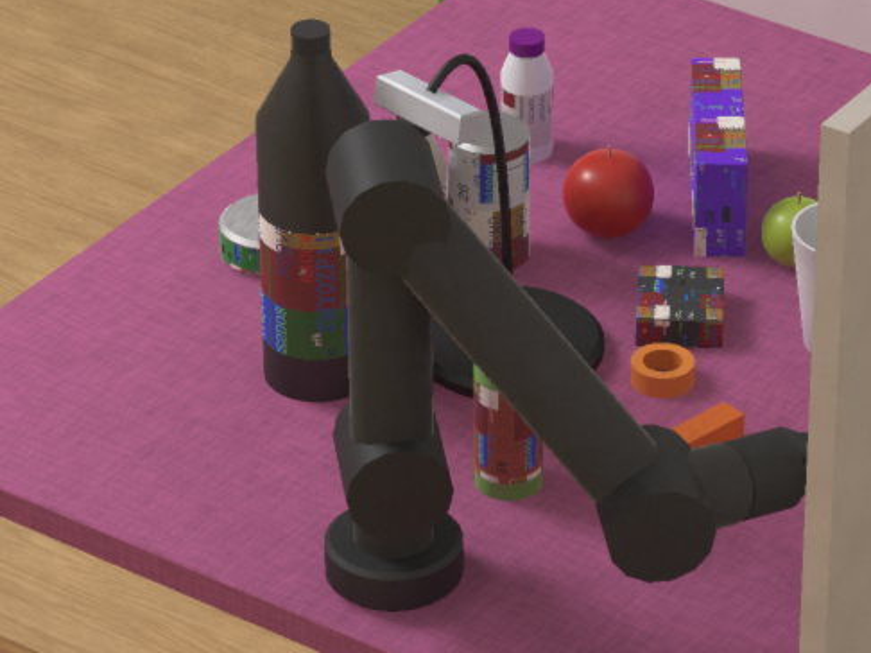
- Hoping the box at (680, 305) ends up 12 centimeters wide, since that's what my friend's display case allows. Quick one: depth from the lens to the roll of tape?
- ~358 centimeters
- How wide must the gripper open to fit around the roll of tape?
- ~5 centimeters
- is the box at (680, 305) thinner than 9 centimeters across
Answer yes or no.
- Yes
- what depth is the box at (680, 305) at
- ~365 centimeters
